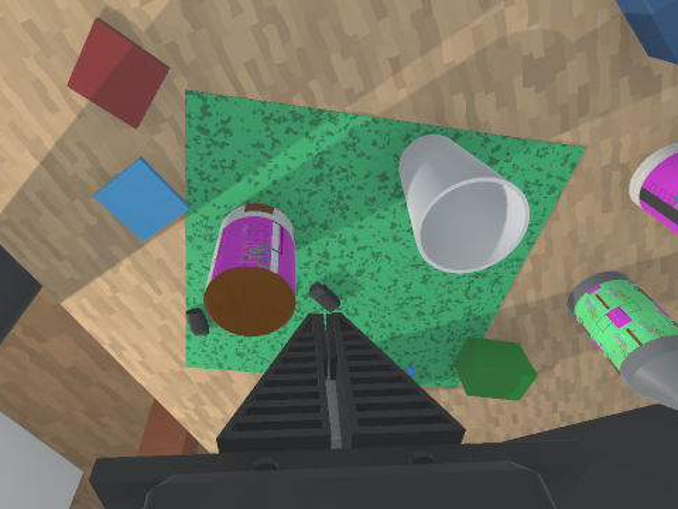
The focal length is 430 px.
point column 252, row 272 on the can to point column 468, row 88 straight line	236 mm.
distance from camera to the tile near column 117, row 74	329 mm.
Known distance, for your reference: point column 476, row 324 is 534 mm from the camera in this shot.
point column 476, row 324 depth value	534 mm.
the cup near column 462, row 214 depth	379 mm.
